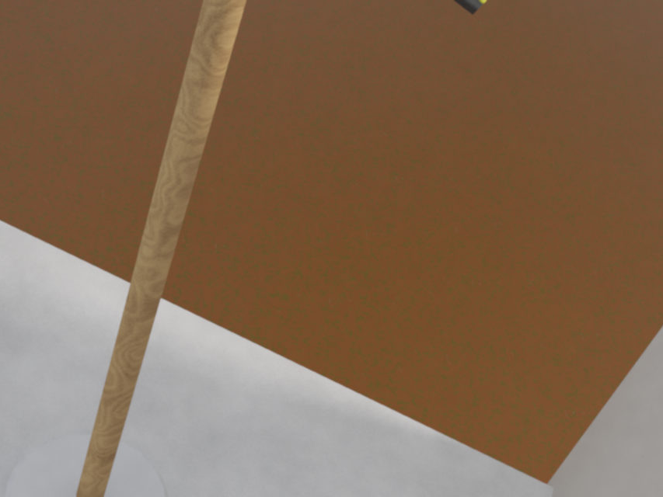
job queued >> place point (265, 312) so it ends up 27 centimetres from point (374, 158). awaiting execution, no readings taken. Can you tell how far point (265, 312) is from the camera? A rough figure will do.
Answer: 175 centimetres
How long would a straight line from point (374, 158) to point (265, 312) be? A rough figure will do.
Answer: 59 centimetres
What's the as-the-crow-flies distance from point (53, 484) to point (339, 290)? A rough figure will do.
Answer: 145 centimetres
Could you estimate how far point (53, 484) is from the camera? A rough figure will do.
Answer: 41 centimetres
